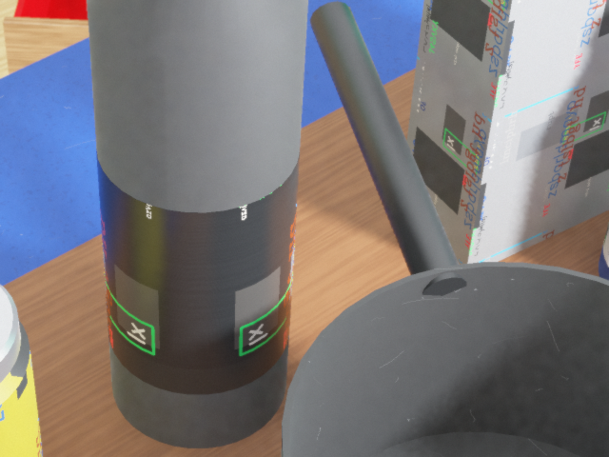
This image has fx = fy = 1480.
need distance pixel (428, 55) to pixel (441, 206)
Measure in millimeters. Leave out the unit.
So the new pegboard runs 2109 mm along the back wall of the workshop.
88
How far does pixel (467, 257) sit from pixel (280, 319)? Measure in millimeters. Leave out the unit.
153
